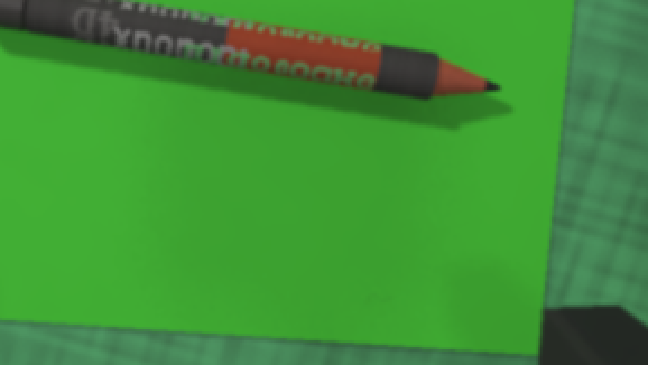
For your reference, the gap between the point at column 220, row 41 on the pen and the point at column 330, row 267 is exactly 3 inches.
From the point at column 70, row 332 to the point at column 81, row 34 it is 3.6 inches.
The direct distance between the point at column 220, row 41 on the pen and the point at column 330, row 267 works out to 3 inches.
